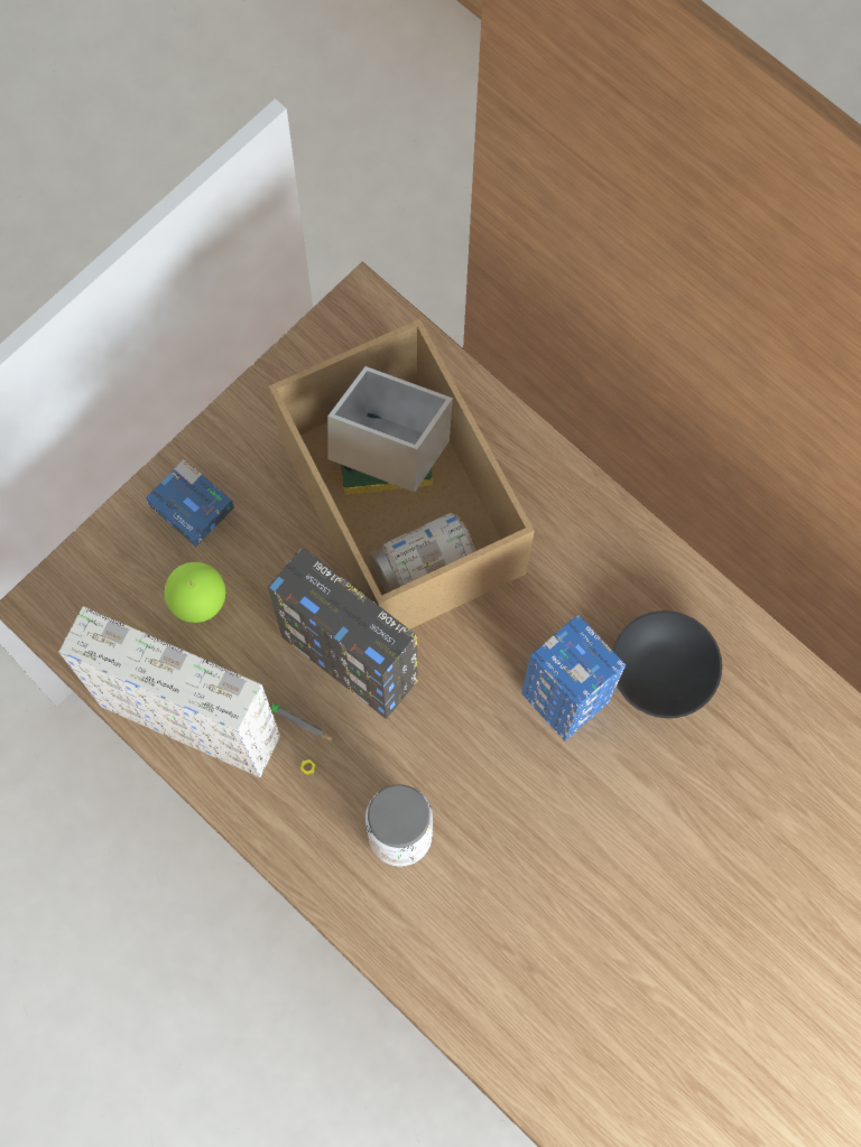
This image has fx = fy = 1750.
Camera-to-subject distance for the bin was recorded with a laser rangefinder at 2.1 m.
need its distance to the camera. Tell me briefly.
2.1 m.

